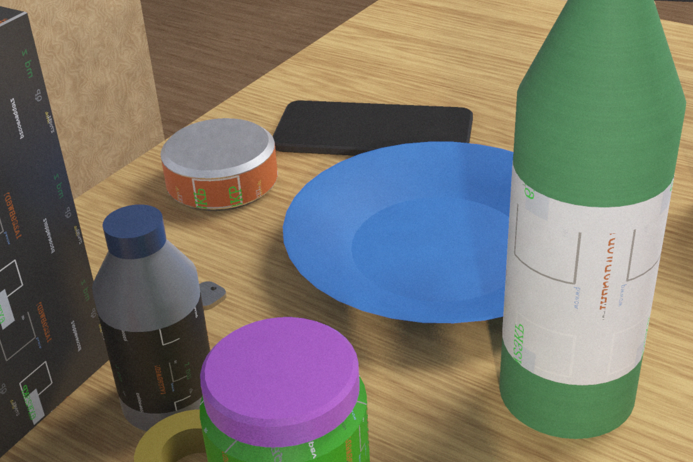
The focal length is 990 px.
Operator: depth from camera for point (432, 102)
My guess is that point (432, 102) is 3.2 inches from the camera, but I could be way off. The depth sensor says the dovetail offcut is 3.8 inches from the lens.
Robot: ~33.6 inches.
